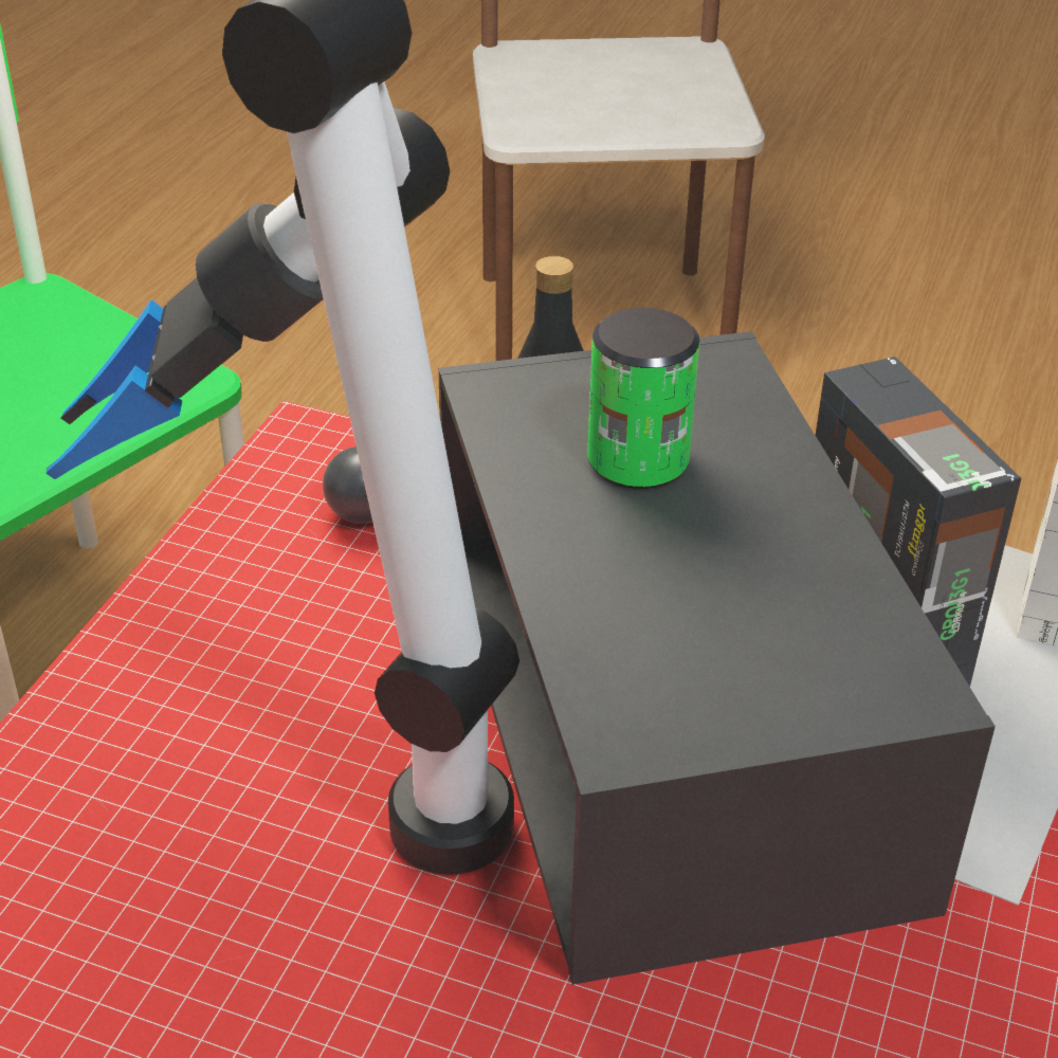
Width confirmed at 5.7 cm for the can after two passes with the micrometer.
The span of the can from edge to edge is 5.7 cm.
